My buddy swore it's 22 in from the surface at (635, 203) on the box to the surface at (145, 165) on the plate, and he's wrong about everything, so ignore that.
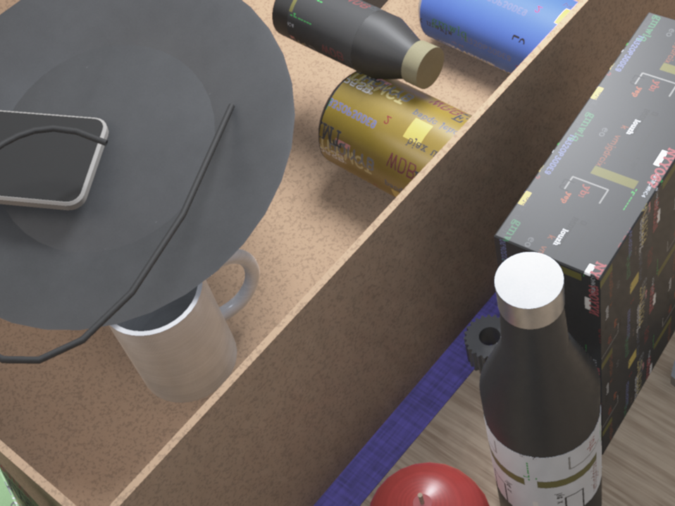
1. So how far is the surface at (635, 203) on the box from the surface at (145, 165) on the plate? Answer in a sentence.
My estimate is 13.2 in.
